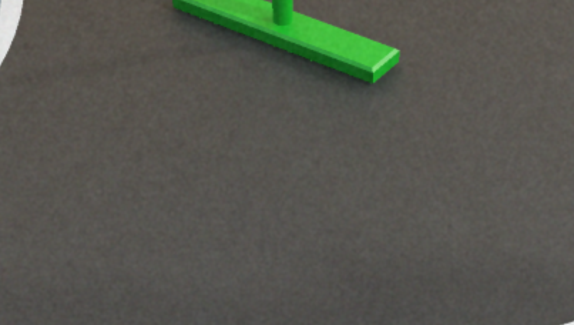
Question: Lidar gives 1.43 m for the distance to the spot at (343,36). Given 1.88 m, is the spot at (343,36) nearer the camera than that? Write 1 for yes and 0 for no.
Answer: 1

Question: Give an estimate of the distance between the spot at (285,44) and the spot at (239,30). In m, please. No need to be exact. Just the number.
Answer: 0.05

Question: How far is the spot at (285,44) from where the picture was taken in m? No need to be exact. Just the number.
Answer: 1.44

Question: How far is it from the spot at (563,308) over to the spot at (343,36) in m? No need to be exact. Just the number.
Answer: 0.34

